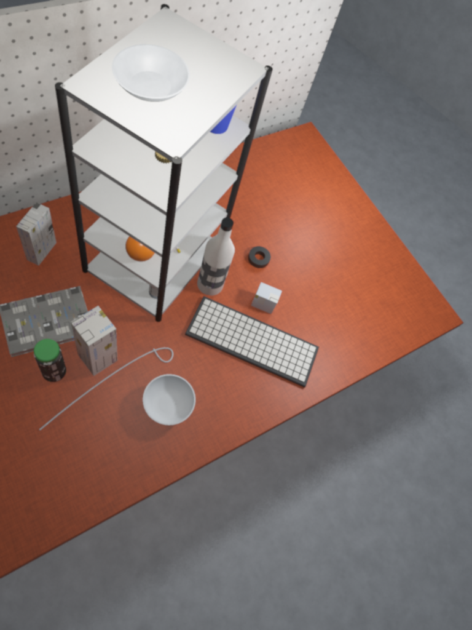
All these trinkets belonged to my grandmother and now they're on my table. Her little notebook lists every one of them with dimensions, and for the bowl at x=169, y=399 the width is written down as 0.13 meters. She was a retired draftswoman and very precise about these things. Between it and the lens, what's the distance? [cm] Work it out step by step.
Real size ≈ 13.0 cm (from the question)
Endpoints: (143, 399), (195, 399)
Size in the image = 195 − 143 = 52 px
Focal length ≈ 530 px
Depth = focal length × real size ÷ size in the image = 530 × 13.0 ÷ 52 = 132.5 cm
